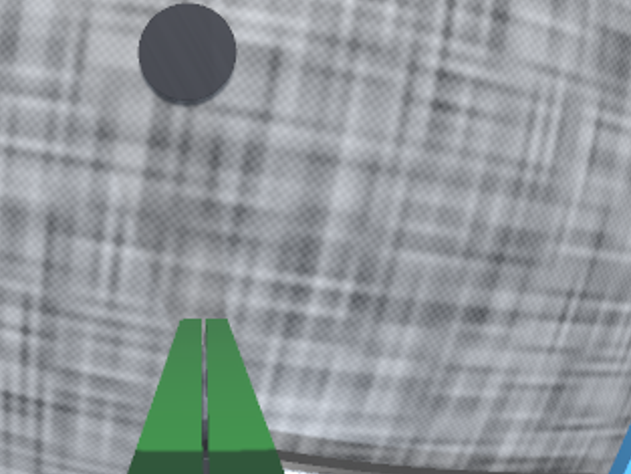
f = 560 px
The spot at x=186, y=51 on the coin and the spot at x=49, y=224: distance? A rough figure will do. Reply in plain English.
The direct distance between the spot at x=186, y=51 on the coin and the spot at x=49, y=224 works out to 0.06 metres.
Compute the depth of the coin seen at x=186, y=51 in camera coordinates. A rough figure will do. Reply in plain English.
The range from the camera to the coin seen at x=186, y=51 is 0.12 metres.
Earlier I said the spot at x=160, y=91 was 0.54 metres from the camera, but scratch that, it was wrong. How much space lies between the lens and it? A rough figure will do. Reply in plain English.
The spot at x=160, y=91 has a depth from the camera of 0.12 metres.
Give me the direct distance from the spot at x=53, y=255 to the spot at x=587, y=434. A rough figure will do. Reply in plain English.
Going straight from the spot at x=53, y=255 to the spot at x=587, y=434 covers 0.18 metres.
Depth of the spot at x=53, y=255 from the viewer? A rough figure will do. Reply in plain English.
The spot at x=53, y=255 is at a depth of 0.13 metres.
